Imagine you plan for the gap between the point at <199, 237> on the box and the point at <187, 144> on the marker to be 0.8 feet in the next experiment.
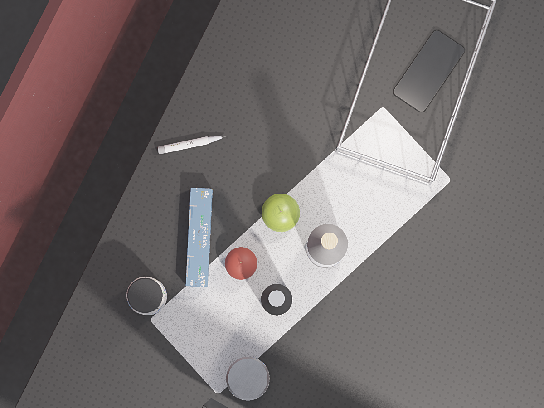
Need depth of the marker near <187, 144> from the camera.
Roughly 11.9 feet.
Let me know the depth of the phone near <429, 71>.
Roughly 12 feet.
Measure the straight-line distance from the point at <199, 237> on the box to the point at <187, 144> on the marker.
Roughly 0.6 feet.
